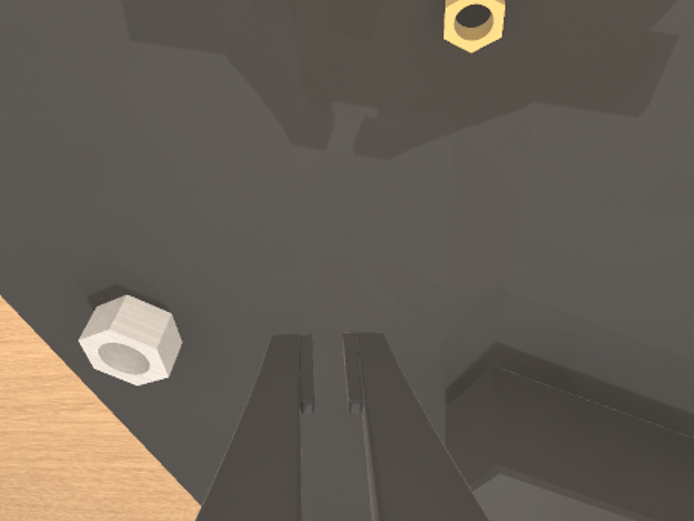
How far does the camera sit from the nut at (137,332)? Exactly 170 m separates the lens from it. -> 170 m can't be right. It looks like about 174 millimeters.
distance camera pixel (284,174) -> about 138 millimeters
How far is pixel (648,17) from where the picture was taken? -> about 104 millimeters
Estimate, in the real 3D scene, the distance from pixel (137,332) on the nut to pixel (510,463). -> about 108 millimeters
